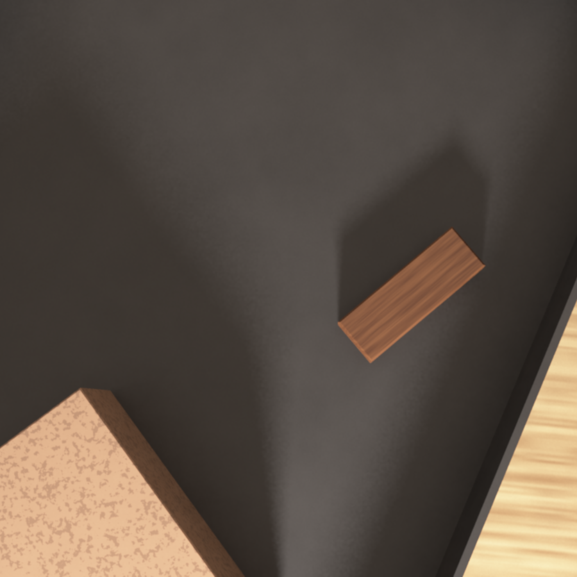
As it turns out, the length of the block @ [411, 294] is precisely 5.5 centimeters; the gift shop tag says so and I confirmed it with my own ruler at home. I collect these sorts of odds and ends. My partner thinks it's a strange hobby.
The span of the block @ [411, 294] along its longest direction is 5.5 centimeters.
